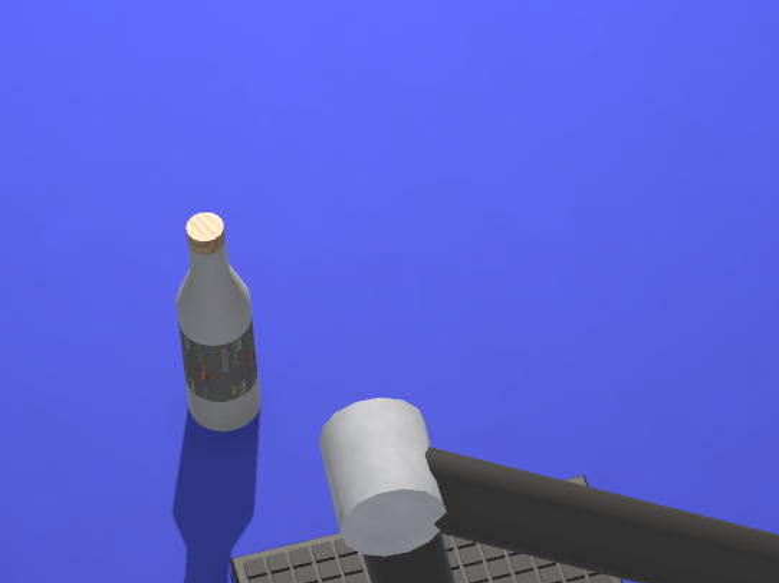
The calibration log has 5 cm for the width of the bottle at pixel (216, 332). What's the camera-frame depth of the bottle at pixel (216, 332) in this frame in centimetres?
372
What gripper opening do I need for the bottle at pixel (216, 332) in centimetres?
5
